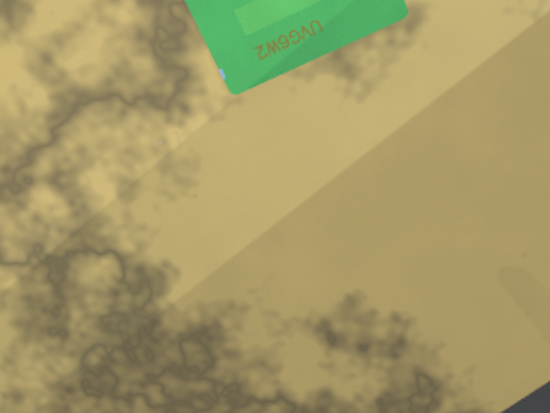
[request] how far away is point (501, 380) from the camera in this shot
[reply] about 17.3 inches
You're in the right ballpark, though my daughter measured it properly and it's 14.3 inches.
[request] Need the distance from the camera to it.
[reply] 14.3 inches
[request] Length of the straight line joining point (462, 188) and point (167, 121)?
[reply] about 4.6 inches
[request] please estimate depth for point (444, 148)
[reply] about 12.9 inches
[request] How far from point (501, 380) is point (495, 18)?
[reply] about 5.9 inches
